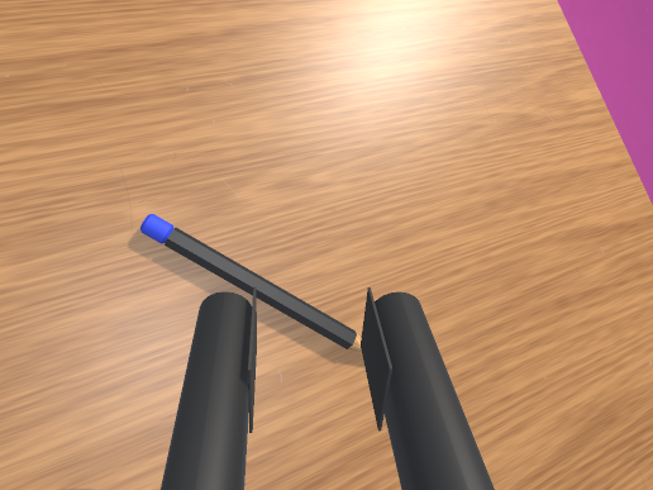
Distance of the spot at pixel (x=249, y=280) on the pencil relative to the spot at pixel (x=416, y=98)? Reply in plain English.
~4.3 inches

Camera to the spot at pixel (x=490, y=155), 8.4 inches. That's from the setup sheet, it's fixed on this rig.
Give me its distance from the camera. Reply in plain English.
It's 8.4 inches.

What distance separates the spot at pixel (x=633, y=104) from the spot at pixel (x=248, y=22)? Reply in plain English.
It comes to 51.7 inches.

